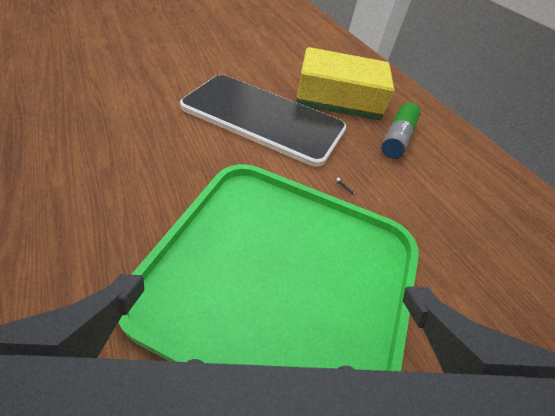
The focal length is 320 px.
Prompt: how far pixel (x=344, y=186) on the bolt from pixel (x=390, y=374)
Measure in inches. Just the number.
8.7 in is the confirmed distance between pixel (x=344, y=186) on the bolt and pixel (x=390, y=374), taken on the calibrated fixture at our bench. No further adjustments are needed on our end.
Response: 8.7

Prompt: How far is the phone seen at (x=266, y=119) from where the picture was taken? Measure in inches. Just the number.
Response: 13

